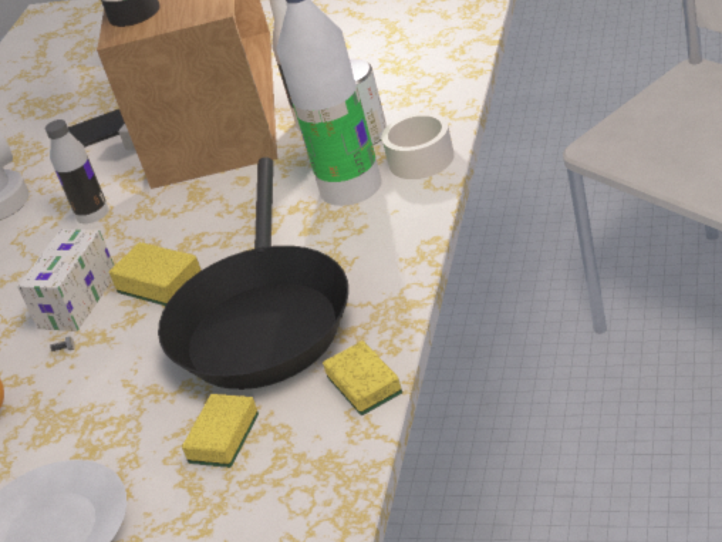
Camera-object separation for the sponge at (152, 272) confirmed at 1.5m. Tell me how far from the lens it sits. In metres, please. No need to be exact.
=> The depth is 1.5m.
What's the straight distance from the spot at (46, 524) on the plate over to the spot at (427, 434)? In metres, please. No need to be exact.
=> Straight line: 1.2m.
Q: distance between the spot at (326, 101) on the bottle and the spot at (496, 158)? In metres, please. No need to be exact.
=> It comes to 1.5m.
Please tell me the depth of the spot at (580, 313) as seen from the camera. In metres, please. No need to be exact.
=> The camera is 2.5m from the spot at (580, 313).
